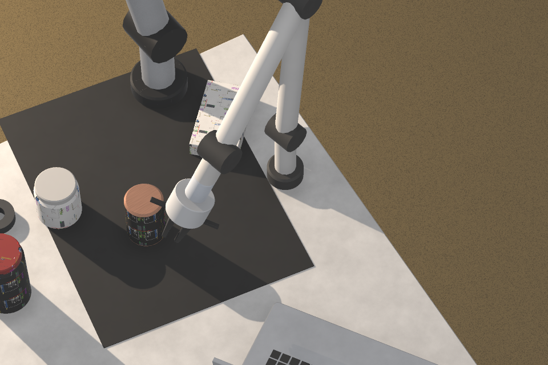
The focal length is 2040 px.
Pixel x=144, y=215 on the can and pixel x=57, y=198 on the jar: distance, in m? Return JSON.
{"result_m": 0.17}
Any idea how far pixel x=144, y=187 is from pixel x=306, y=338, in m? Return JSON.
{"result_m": 0.41}
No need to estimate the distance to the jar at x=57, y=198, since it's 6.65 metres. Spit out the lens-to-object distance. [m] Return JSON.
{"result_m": 6.65}
